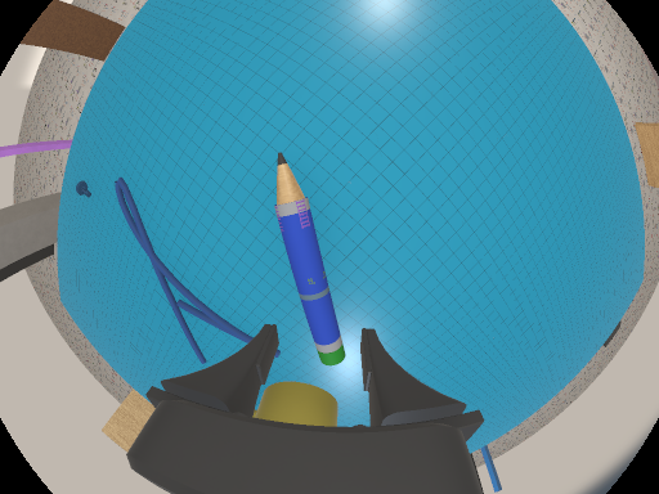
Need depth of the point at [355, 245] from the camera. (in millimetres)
~139 mm.
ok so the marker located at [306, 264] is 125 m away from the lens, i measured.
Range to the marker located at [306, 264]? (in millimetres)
125 m can't be right. It looks like about 125 mm.
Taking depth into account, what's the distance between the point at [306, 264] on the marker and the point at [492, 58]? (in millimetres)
~188 mm.
